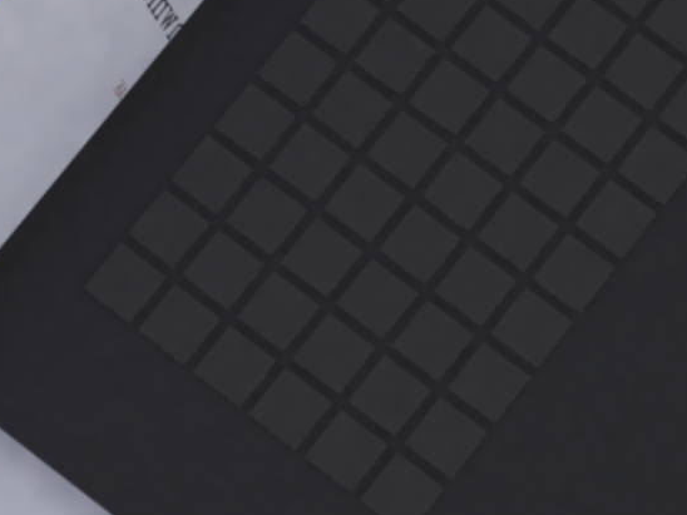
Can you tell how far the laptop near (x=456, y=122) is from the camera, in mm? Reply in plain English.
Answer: The z-distance from the camera to the laptop near (x=456, y=122) is 957 mm.
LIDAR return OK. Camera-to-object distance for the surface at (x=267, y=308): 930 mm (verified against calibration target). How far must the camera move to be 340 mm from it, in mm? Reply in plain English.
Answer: That would be 590 mm.
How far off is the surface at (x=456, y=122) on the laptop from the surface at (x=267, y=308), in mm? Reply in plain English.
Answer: Taking depth into account, the surface at (x=456, y=122) on the laptop and the surface at (x=267, y=308) are 72 mm apart.
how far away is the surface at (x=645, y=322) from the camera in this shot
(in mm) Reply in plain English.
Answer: The camera is separated from the surface at (x=645, y=322) by 927 mm.
